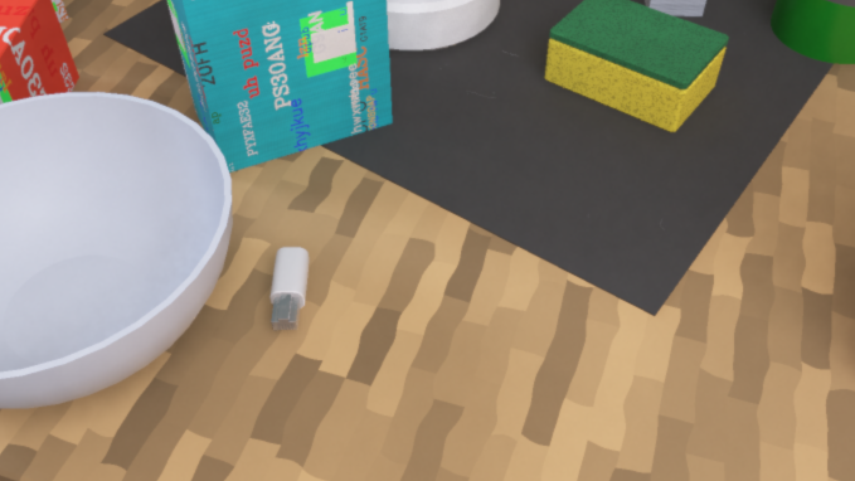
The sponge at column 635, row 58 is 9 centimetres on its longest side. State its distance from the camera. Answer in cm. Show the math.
Physical size: about 9.0 cm (as stated)
Edges: (550, 30), (711, 87)
Size in pixels = sqrt((711 - 550)^2 + (87 - 30)^2) = 171 px
Focal length: about 860 px
Distance from the camera = focal length * physical size / size in pixels = 860 * 9.0 / 171 = 45.3 cm
